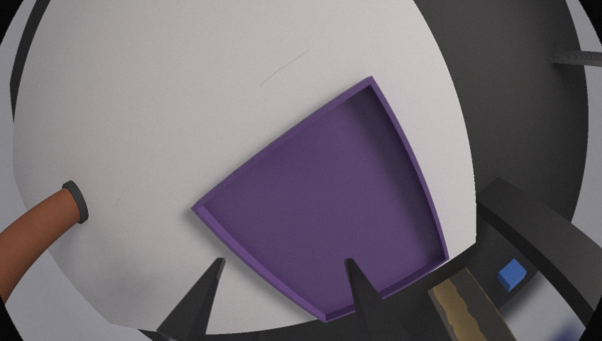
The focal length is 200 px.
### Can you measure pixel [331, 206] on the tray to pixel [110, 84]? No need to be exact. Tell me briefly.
Straight line: 32 cm.

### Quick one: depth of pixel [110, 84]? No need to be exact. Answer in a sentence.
Its depth is about 16 cm.

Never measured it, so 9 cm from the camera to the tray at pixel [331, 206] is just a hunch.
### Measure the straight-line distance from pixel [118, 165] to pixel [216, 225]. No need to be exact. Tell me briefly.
Straight line: 17 cm.

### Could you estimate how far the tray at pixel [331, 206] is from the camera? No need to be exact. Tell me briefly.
Close to 21 cm.

